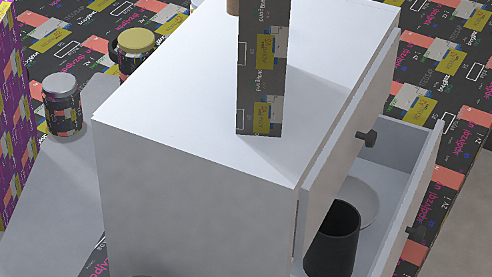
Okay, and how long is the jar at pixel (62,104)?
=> 120 mm or so.
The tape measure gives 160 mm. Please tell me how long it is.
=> It's 160 mm, as stated.
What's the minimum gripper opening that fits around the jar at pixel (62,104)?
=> 89 mm
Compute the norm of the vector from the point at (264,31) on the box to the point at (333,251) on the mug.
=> I get 540 mm.
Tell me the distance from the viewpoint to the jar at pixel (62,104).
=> The depth is 1896 mm.
